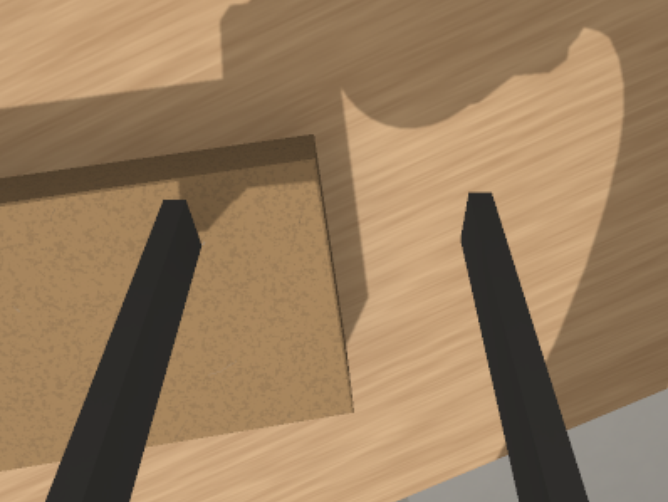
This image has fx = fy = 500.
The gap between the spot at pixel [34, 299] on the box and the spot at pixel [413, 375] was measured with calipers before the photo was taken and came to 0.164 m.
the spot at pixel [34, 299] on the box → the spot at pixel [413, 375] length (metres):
0.164
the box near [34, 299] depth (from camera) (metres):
0.173
